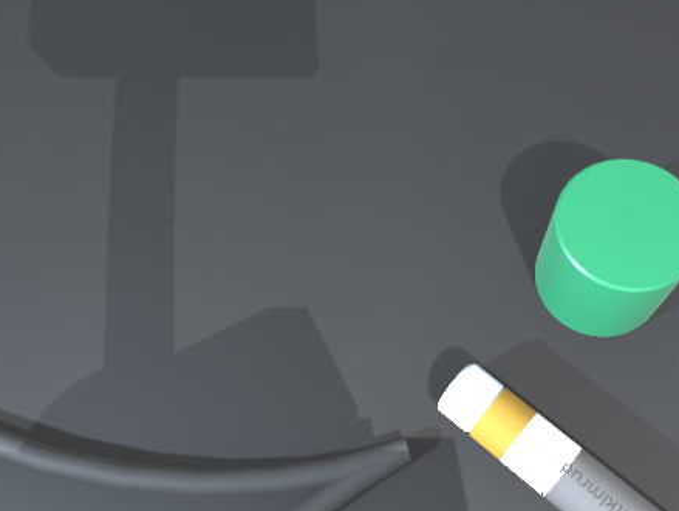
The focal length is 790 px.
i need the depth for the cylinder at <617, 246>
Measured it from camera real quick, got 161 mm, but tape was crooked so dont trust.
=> It's about 181 mm away.
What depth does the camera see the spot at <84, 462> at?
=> The spot at <84, 462> sits about 201 mm away.
